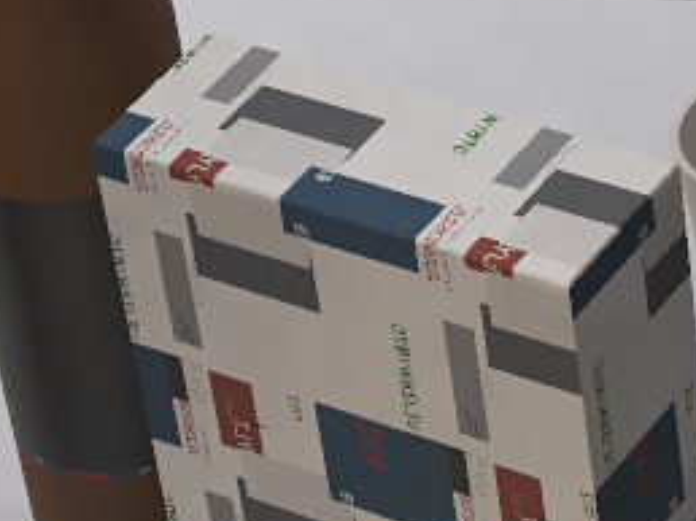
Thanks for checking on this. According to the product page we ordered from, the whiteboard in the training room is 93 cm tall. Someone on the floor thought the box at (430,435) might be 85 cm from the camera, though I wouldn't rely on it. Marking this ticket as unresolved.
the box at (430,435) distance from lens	123 cm
